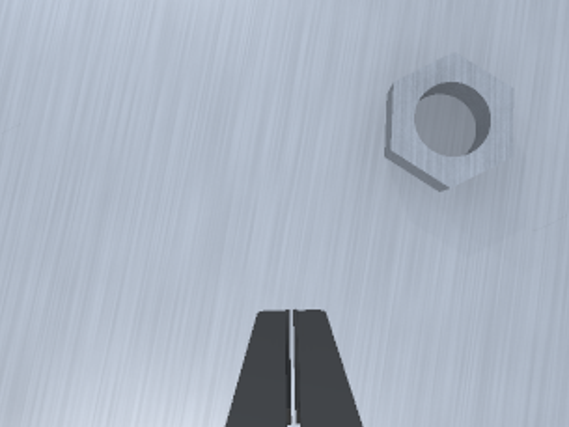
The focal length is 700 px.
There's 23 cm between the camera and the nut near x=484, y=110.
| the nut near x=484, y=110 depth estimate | 23 cm |
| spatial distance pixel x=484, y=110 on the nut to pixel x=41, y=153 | 15.6 cm |
